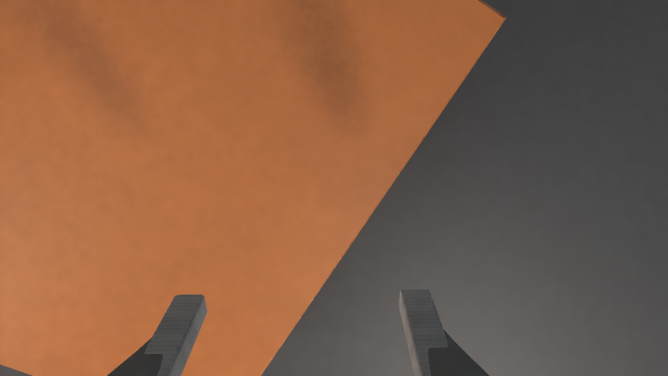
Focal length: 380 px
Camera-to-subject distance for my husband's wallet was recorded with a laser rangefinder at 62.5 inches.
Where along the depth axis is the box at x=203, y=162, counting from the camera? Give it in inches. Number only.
5.1
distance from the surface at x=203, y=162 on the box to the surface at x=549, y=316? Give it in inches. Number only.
9
